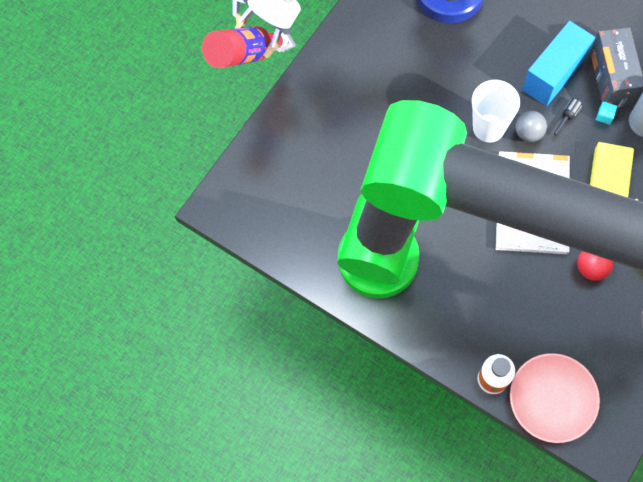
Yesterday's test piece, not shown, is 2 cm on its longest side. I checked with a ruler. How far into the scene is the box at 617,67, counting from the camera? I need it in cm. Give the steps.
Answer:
Real size ~ 14.4 cm
Opposite edges: (608, 30), (626, 106)
Size in pixels = sqrt((626 - 608)**2 + (106 - 30)**2) = 78 px
Focal length ~ 890 px
Depth = focal length * real size / size in pixels = 890 * 14.4 / 78 = 164.3 cm
